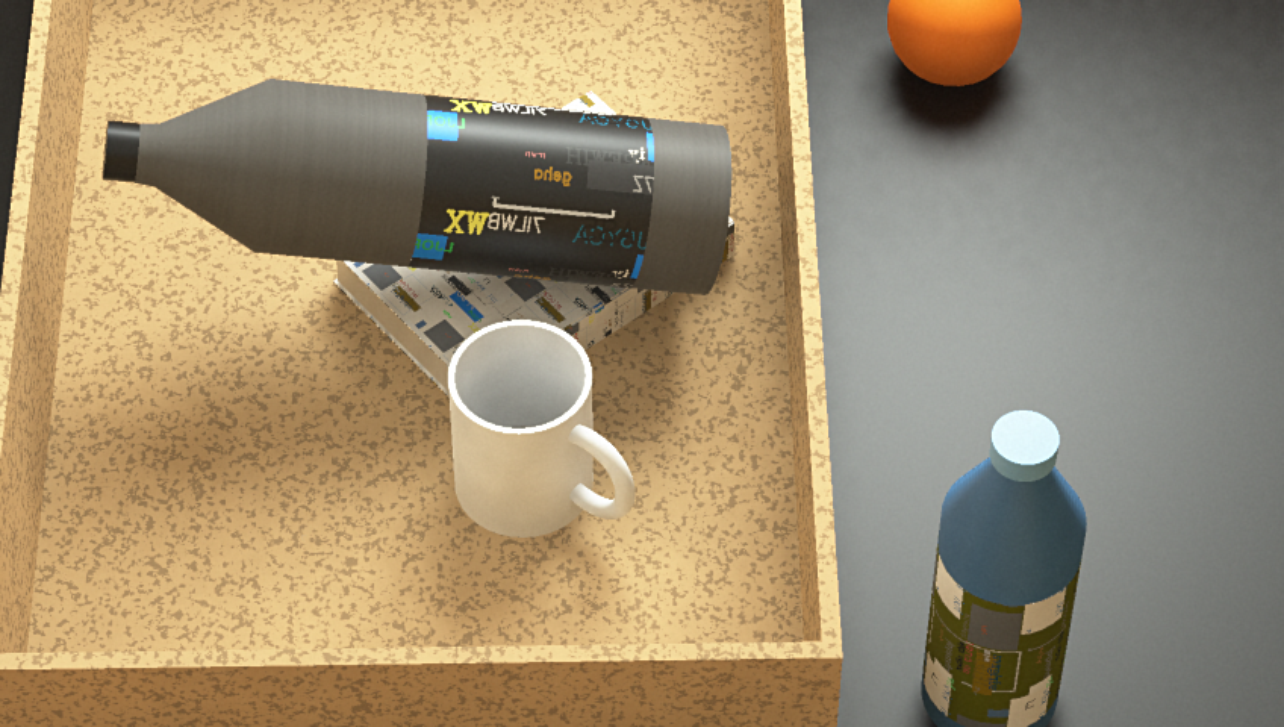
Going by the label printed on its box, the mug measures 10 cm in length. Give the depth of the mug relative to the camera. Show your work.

Physical span = 10.0 cm, as given
Opposite edges: (509, 322), (554, 531)
Span in the image = √((554 − 509)² + (531 − 322)²) = 214 px
Focal length ≈ 3640 px
Distance = focal length × physical span / span in the image = 3640 × 10.0 / 214 = 170.1 cm
